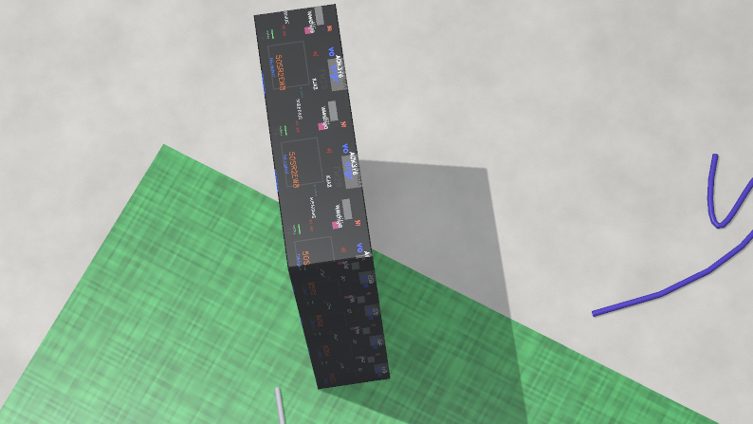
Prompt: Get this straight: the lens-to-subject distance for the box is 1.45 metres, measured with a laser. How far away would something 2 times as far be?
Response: That would be 2.9 metres.

